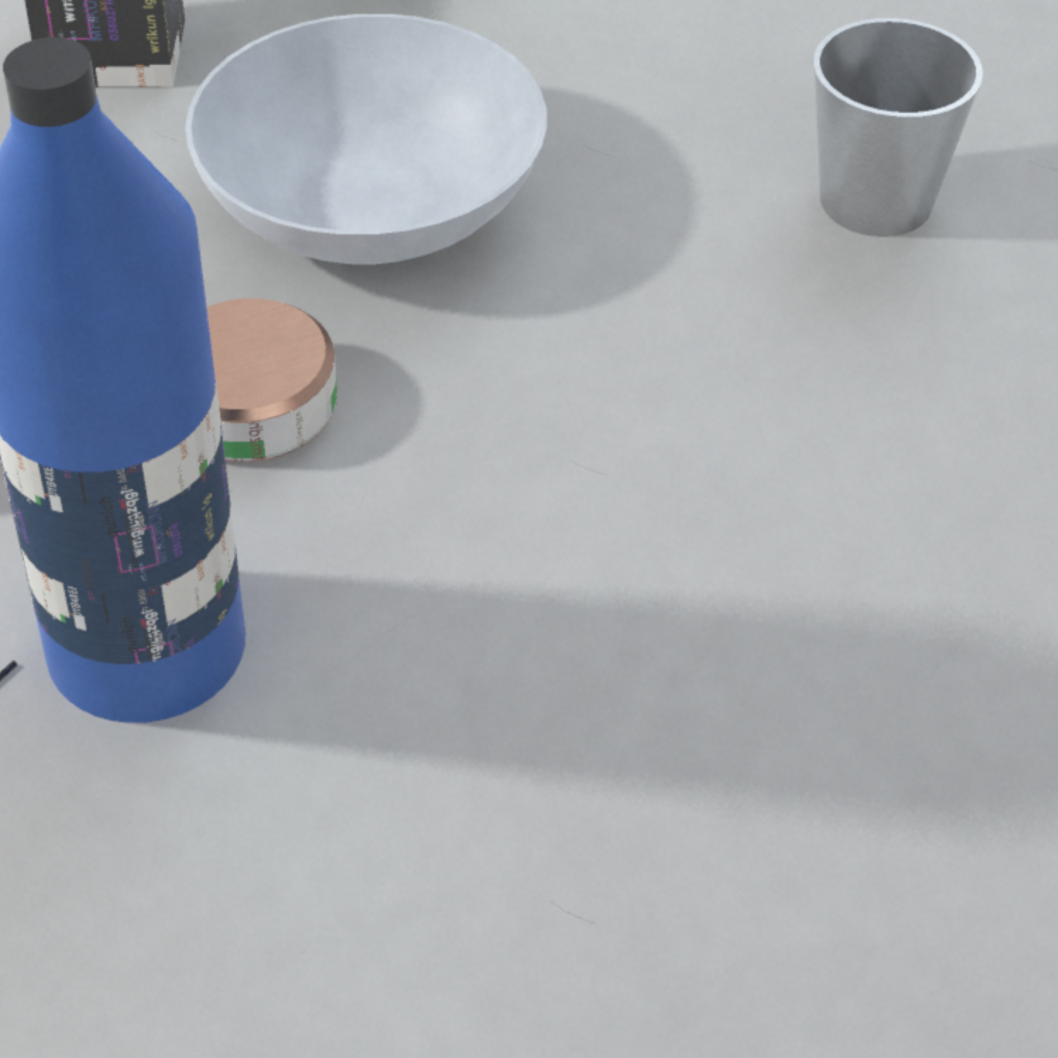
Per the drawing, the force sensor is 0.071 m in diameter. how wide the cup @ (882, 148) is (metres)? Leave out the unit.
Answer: 0.072
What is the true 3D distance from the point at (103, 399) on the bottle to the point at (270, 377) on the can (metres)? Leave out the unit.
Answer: 0.237
